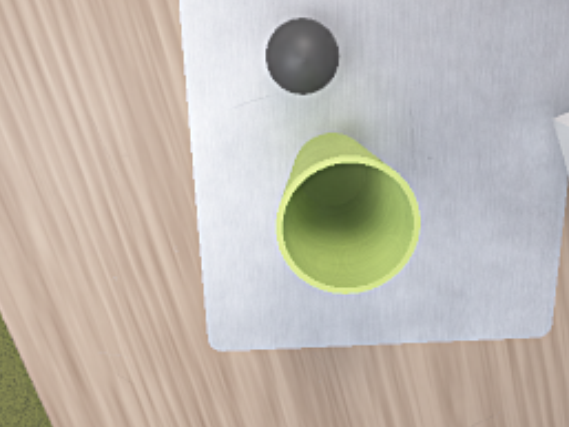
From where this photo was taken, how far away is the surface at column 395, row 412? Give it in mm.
470
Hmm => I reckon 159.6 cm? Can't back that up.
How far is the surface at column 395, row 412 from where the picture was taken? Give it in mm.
470
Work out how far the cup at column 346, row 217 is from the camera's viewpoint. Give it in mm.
401
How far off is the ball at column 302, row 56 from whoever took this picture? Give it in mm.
361
